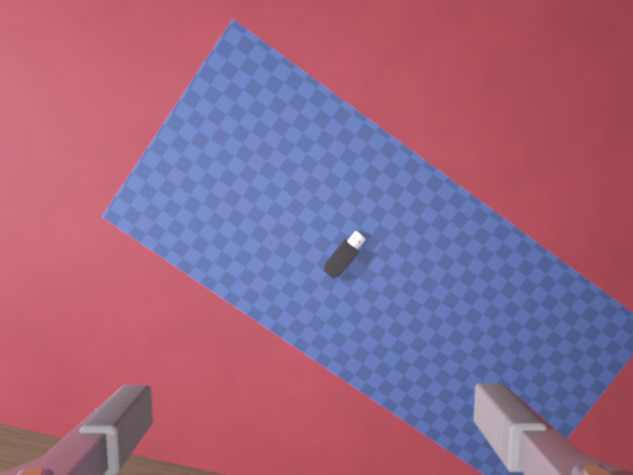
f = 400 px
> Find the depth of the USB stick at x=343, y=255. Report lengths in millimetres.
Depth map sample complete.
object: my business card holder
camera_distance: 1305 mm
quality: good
357 mm.
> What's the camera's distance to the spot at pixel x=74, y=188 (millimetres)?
356 mm.
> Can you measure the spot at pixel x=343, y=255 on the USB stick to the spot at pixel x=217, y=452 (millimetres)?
224 mm.
